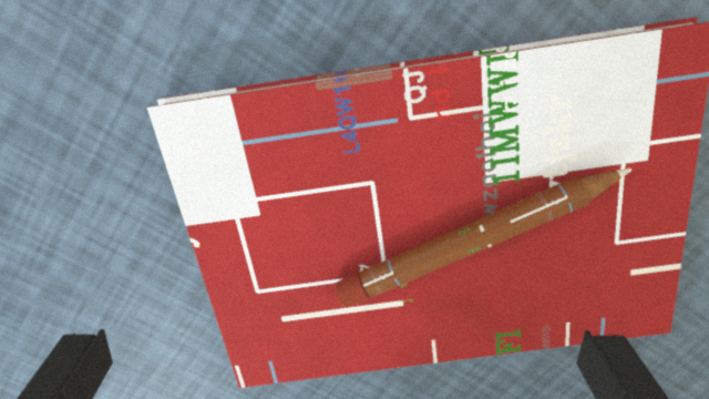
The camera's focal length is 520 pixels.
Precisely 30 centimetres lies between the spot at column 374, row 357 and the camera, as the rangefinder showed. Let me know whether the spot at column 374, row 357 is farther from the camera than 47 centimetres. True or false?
false
